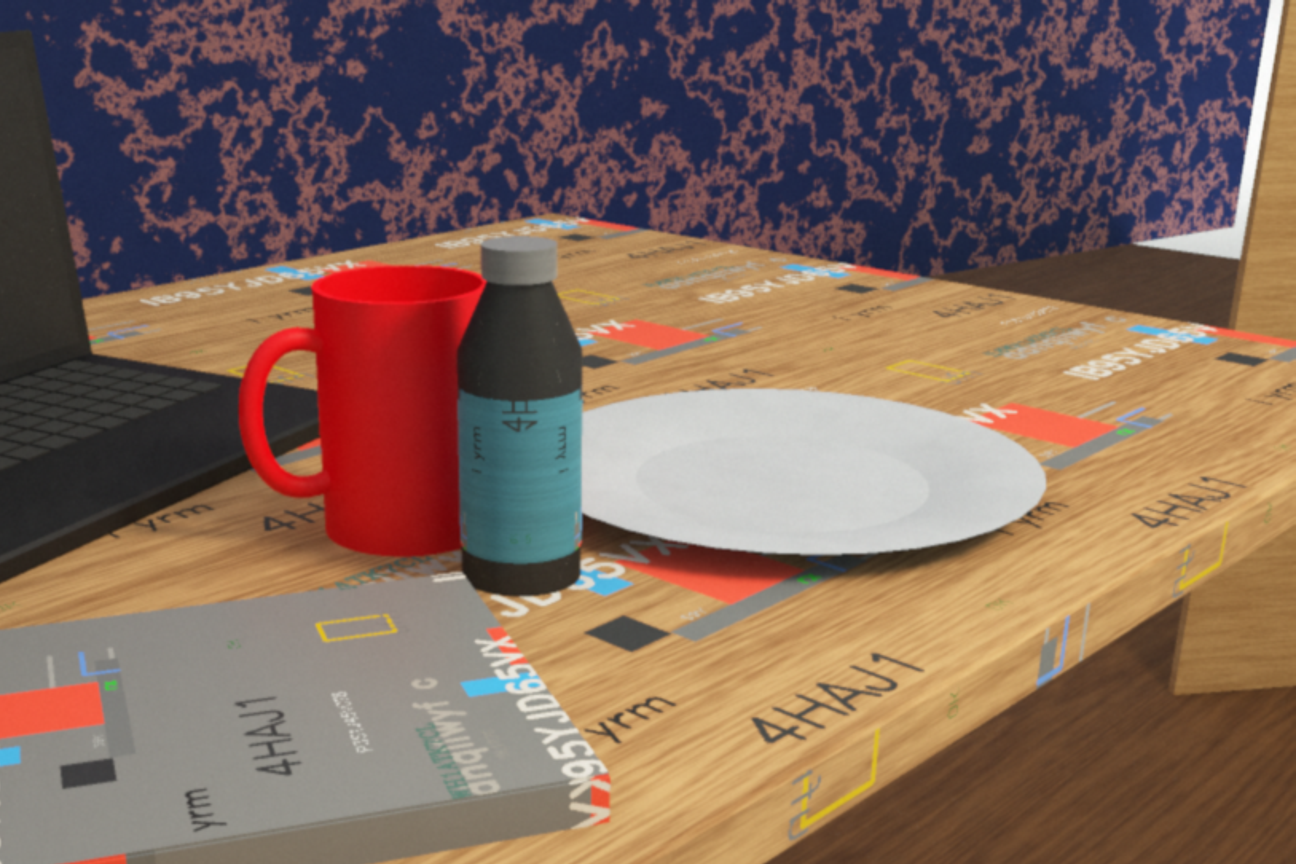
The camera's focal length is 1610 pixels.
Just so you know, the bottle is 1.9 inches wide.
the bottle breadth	1.9 inches
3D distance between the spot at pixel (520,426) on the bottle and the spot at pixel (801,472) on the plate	8.1 inches
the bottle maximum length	5.6 inches
